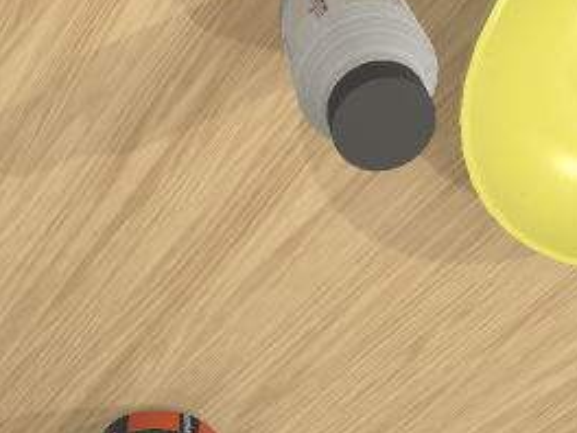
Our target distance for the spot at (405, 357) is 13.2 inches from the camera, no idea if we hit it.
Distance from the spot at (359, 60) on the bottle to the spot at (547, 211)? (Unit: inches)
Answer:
5.9 inches
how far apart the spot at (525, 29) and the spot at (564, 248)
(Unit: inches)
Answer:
3.6 inches
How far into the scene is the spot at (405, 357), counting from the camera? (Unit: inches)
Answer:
17.1 inches
